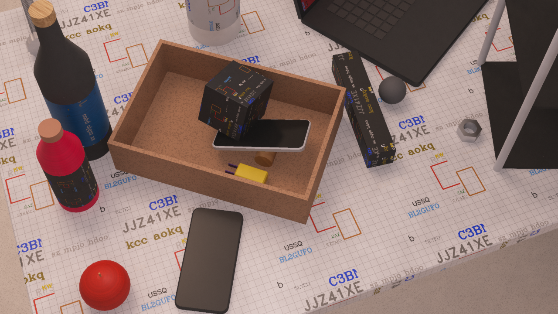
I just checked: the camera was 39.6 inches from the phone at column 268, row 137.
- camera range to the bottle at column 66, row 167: 35.6 inches
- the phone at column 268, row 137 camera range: 39.6 inches
